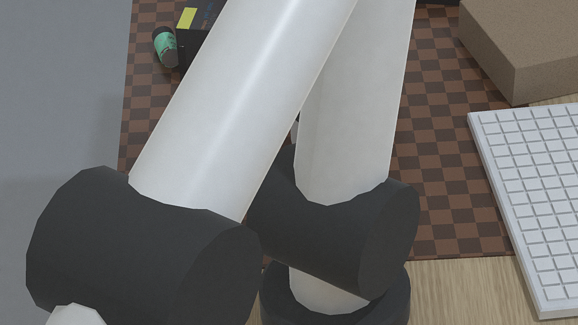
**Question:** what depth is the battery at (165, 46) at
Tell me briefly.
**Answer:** The z-distance from the camera to the battery at (165, 46) is 152.8 centimeters.

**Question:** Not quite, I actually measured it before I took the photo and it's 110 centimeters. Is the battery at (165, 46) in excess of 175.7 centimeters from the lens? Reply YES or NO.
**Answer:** NO

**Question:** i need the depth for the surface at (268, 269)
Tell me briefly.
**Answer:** The depth of the surface at (268, 269) is 87.8 centimeters.

